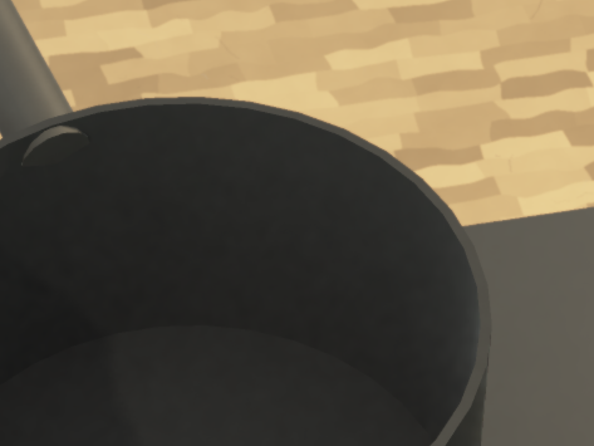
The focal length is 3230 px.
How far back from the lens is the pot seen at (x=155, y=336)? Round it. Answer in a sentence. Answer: Its depth is about 99 cm.
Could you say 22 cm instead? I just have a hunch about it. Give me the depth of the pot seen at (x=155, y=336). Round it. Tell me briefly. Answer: Somewhere near 99 cm.
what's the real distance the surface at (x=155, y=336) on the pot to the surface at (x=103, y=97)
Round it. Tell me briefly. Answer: About 128 cm apart.
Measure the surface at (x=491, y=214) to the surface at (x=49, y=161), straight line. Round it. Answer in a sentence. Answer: I'd say 126 cm.
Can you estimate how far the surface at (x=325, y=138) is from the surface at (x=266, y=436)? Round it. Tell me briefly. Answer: Close to 10 cm.
